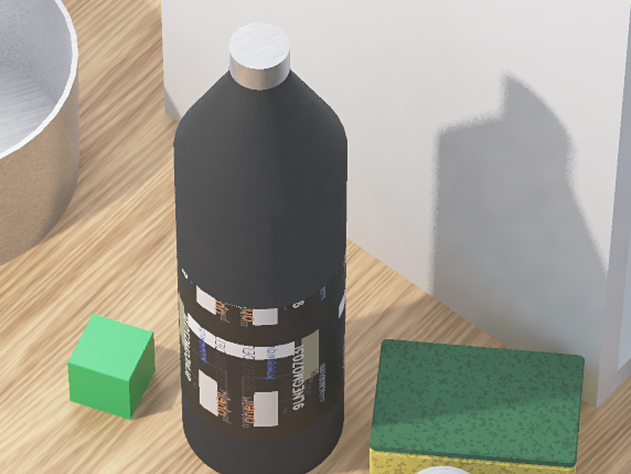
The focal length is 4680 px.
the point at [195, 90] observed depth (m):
2.6
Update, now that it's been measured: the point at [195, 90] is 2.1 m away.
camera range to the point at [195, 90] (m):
2.1
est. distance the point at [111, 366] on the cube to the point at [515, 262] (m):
0.2
